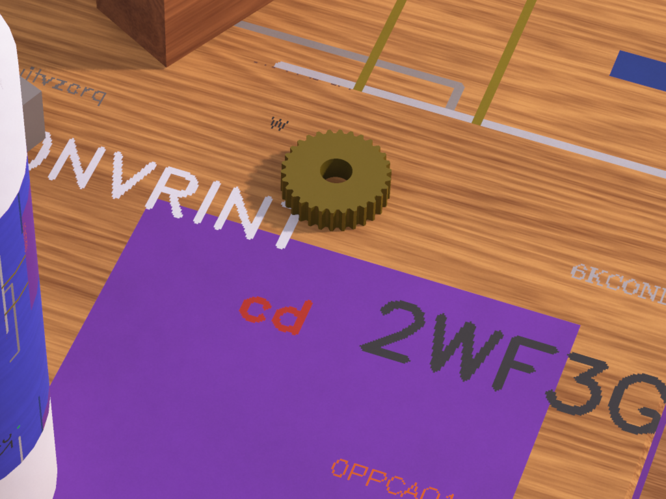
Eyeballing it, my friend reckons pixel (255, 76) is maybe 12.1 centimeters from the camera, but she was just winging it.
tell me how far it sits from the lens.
Looks like 96 centimeters.
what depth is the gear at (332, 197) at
It's 91.3 centimeters away.
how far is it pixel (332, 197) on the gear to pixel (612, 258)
It's about 9.6 centimeters.
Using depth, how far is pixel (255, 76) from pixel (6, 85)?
I get 26.8 centimeters.
